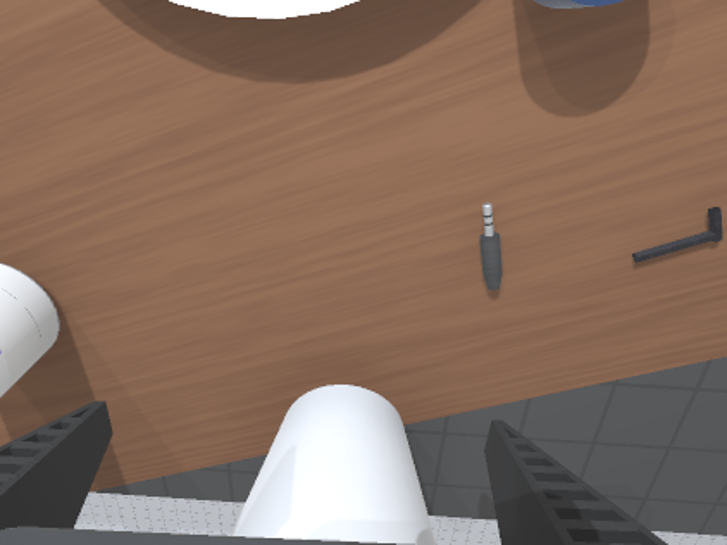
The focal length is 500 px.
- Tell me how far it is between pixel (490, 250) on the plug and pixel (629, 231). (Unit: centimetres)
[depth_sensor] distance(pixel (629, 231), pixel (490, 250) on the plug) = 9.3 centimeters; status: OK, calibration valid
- 9.3 centimeters.
